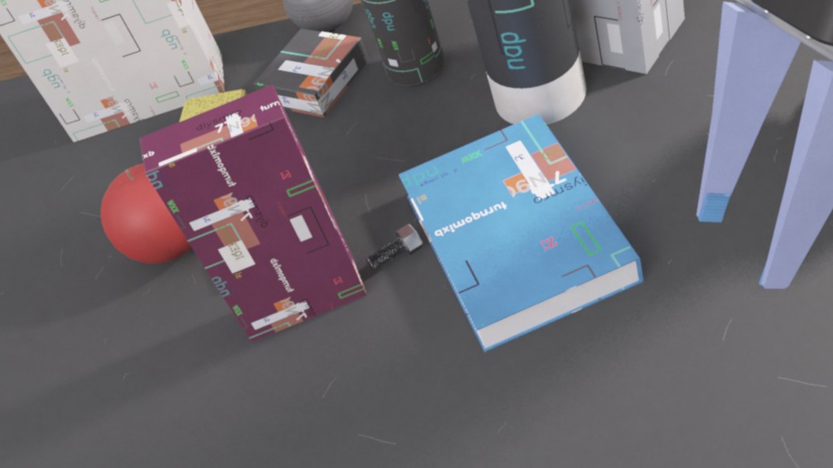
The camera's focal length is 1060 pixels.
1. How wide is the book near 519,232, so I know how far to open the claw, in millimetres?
Probably around 120mm.
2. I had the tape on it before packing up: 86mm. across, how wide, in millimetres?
86mm
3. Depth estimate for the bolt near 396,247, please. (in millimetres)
561mm from the camera.
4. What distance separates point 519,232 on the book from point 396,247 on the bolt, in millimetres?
69mm
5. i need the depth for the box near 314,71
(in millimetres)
664mm from the camera.
